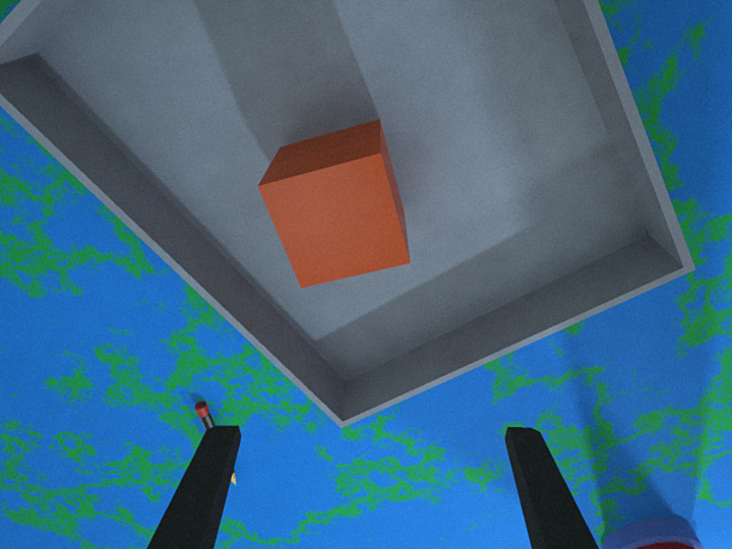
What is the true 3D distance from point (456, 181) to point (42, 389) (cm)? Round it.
around 36 cm

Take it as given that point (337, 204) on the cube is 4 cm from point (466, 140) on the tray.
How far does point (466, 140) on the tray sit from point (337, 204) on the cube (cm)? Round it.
4 cm

